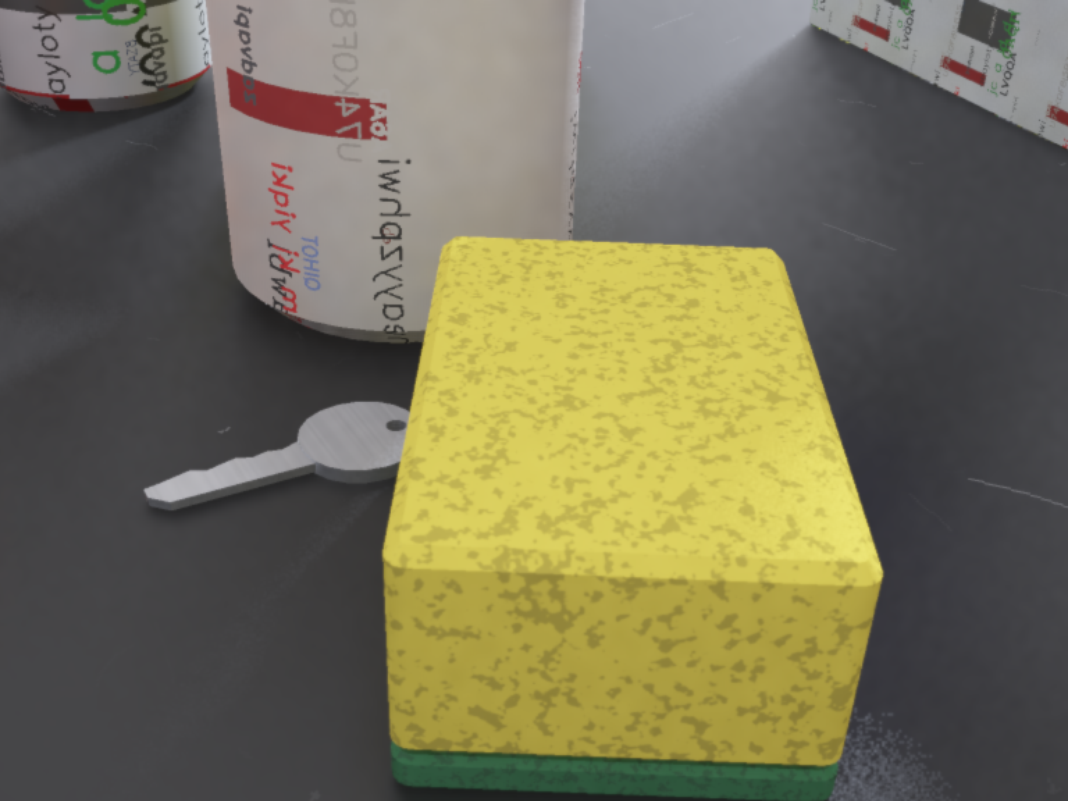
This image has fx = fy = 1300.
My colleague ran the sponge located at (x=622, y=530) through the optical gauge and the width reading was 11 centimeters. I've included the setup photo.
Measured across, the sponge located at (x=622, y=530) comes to 11 centimeters.
